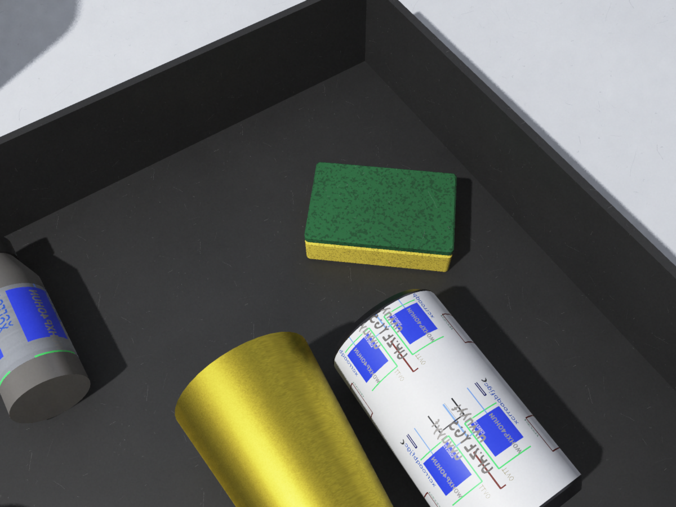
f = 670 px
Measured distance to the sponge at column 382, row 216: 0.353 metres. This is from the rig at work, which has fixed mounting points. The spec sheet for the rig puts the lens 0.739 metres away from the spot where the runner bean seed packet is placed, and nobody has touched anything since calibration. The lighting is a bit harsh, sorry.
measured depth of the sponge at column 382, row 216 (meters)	0.353
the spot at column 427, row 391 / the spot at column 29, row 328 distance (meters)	0.184
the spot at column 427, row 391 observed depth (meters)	0.272
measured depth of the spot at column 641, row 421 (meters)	0.321
